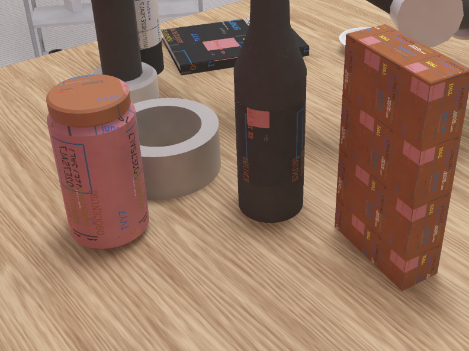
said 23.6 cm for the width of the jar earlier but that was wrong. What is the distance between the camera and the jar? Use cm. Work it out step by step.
Real size ~ 6.4 cm
Edge pixels: (56, 167), (140, 156)
Size in the image = sqrt((140 - 56)**2 + (167 - 156)**2) = 85 px
Focal length ~ 660 px
Distance from the camera = focal length * real size / size in the image = 660 * 6.4 / 85 = 49.7 cm
